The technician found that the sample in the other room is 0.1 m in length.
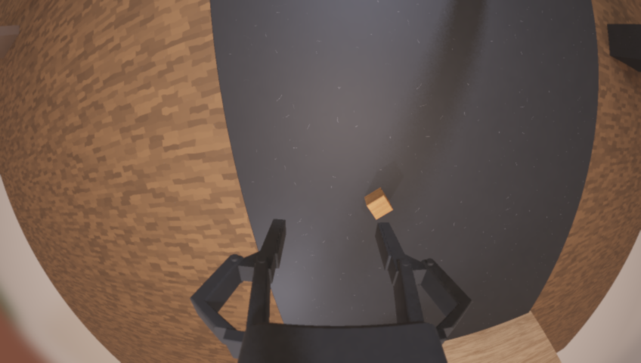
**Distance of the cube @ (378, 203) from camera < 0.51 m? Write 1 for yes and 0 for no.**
1

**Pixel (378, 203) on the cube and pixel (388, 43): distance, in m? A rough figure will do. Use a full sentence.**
The Euclidean distance from pixel (378, 203) on the cube to pixel (388, 43) measures 0.24 m.

